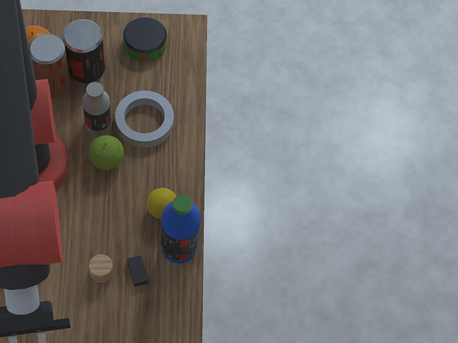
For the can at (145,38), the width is 0.08 m.
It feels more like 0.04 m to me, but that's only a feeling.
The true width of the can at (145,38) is 0.08 m.
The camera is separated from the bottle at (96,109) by 1.6 m.
